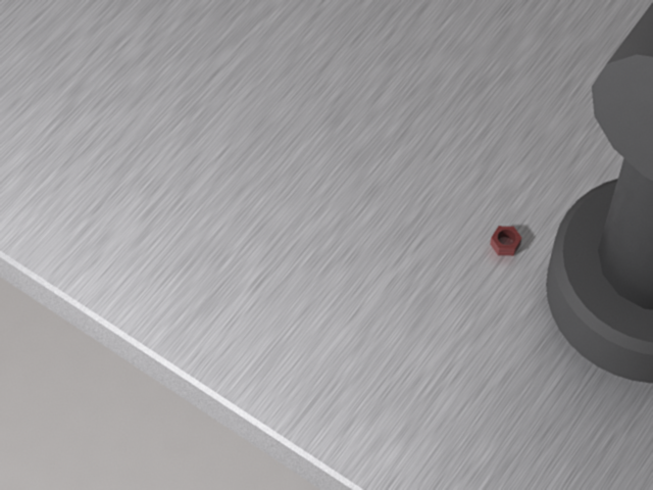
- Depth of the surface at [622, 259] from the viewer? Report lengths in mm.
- approximately 682 mm
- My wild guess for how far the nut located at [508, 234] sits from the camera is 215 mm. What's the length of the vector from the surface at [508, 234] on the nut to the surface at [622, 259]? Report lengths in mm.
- approximately 87 mm
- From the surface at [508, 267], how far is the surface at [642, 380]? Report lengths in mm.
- approximately 85 mm
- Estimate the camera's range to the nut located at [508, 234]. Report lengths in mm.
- approximately 757 mm
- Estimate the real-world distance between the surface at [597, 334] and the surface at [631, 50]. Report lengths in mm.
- approximately 175 mm
